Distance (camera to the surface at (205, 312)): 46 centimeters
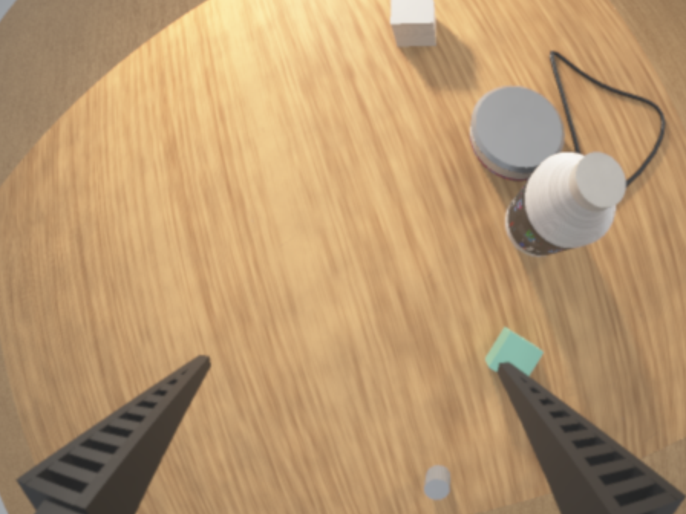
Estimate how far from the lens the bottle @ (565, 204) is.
Roughly 21.5 centimeters
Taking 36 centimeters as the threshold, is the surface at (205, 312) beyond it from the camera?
Yes
